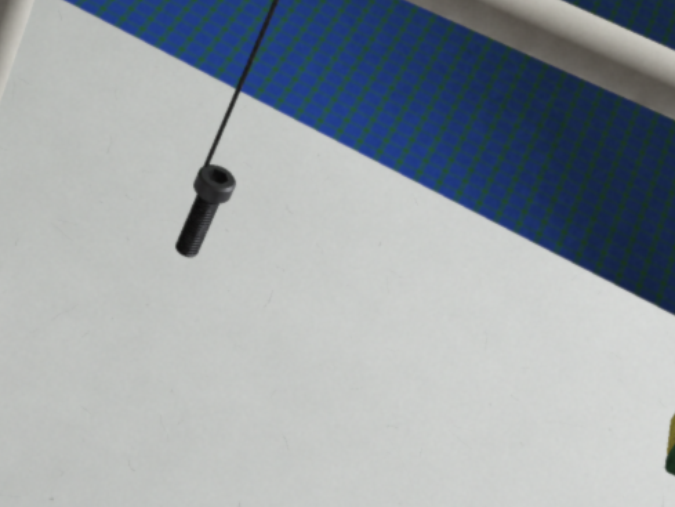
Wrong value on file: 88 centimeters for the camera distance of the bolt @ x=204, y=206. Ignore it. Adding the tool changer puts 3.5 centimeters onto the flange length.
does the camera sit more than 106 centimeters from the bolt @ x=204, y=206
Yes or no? No
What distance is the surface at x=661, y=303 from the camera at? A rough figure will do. 234 centimeters
